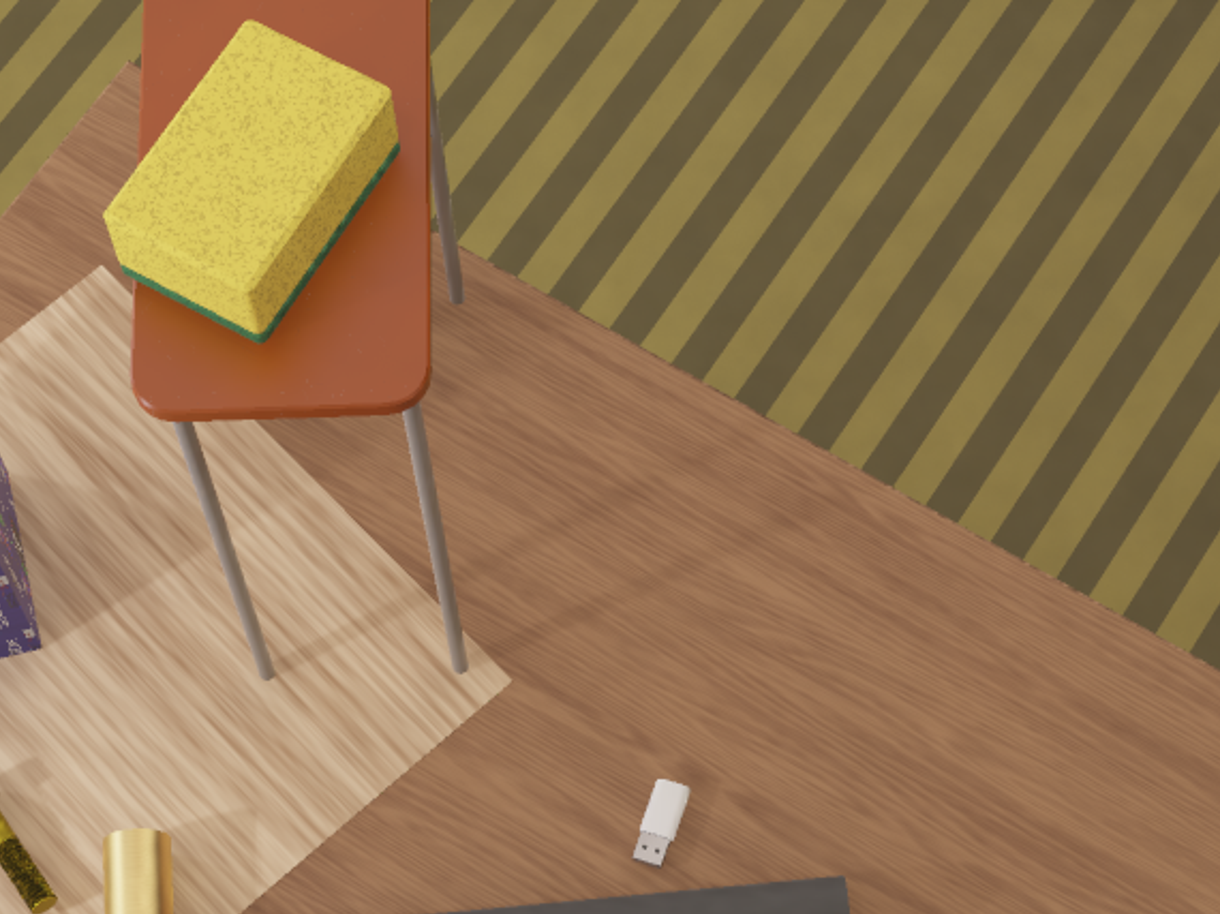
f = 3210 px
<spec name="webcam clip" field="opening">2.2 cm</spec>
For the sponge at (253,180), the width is 6.6 cm.
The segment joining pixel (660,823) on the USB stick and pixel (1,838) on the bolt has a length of 26.1 cm.
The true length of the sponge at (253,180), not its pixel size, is 9.4 cm.
